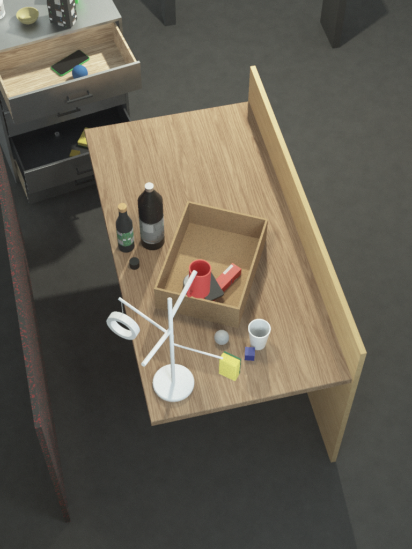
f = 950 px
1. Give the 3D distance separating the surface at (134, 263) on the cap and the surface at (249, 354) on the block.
Measured in 3D, the distance from the surface at (134, 263) on the cap to the surface at (249, 354) on the block is 0.55 m.
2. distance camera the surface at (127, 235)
Measured from the camera, the surface at (127, 235) is 3.38 m away.
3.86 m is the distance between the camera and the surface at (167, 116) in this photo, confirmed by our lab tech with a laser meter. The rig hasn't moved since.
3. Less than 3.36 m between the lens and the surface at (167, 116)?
No.
